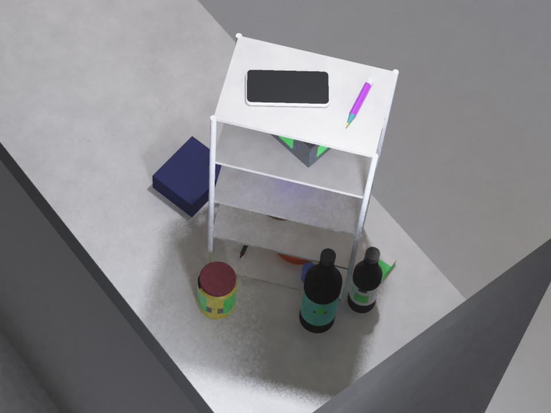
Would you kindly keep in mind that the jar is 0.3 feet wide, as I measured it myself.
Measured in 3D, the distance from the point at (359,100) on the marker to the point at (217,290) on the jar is 2.2 feet.
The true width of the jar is 0.3 feet.
